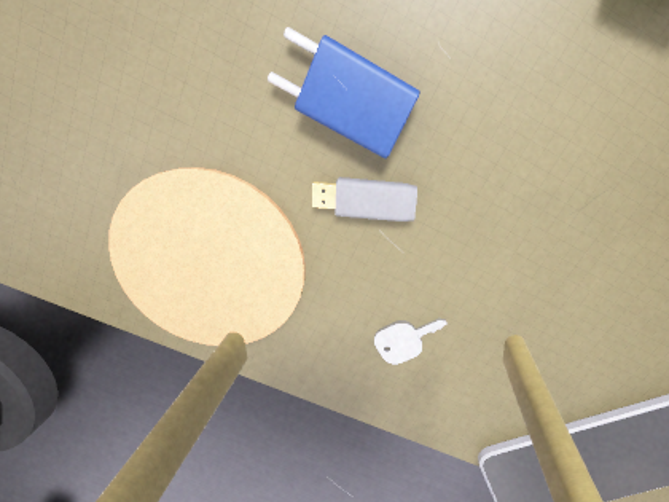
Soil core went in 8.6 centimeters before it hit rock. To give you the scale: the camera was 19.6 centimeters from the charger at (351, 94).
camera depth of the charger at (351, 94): 19.6 centimeters
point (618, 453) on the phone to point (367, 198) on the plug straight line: 27.3 centimeters
